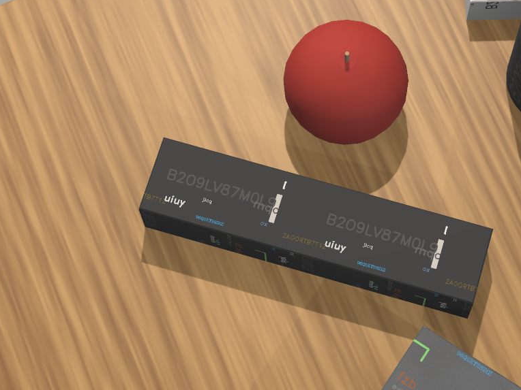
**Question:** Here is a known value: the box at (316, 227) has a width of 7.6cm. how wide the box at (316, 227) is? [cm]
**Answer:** 7.6

